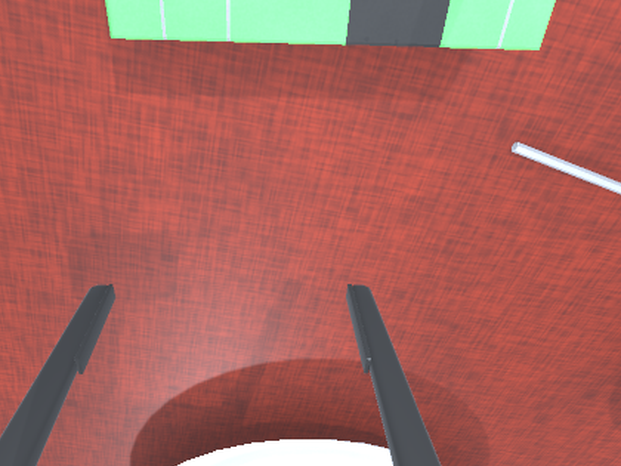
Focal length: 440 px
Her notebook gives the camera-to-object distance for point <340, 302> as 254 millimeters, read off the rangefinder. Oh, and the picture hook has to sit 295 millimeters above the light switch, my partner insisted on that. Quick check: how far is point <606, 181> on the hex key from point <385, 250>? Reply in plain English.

I get 106 millimeters.

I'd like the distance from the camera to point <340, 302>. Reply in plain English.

That's given as 254 millimeters.

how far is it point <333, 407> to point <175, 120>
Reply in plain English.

I get 219 millimeters.

